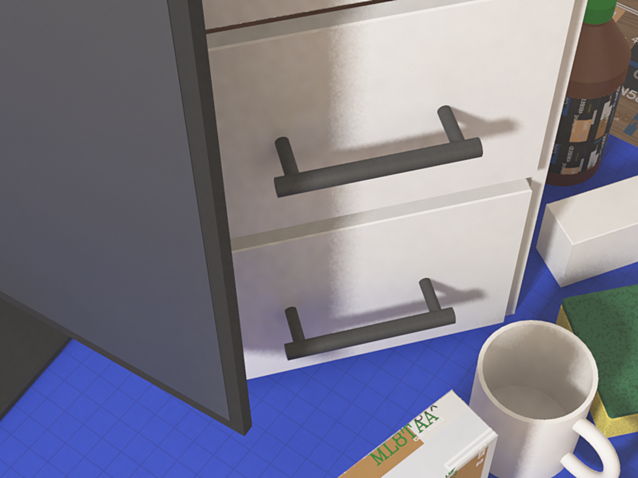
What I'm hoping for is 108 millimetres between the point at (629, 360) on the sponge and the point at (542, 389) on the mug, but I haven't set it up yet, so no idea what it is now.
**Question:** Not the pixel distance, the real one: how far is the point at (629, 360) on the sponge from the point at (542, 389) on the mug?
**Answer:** 63 millimetres.

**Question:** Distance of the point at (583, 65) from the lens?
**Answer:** 812 millimetres.

